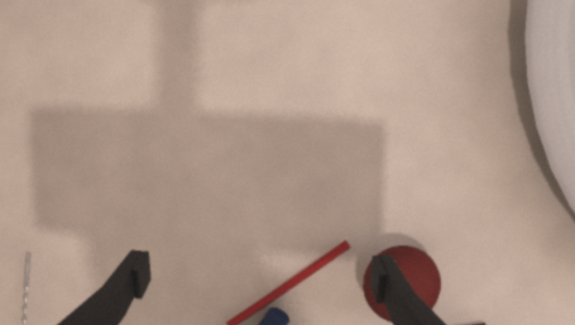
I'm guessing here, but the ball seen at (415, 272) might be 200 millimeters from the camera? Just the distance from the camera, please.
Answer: 238 millimeters
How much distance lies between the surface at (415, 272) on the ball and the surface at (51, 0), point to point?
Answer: 263 millimeters
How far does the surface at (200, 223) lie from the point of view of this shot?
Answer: 290 millimeters
